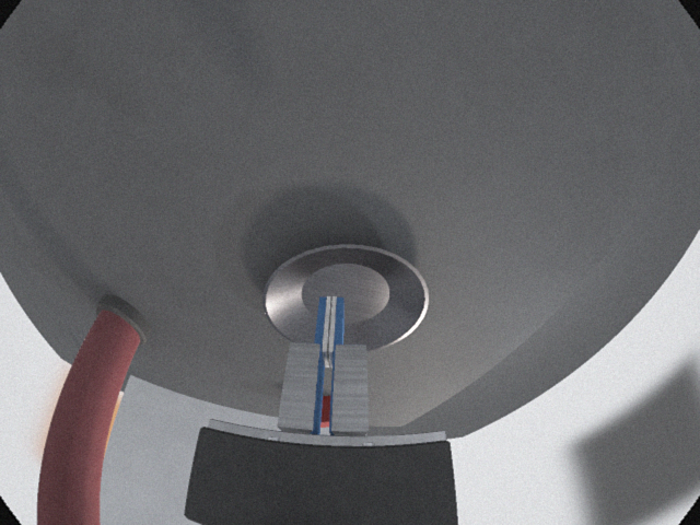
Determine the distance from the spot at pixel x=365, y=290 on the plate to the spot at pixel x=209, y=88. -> 200 mm
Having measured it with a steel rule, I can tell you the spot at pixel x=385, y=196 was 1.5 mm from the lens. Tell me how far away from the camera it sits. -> That 1.5 mm doesn't fit this picture. I'd estimate 177 mm.
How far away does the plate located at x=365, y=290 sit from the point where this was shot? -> 230 mm
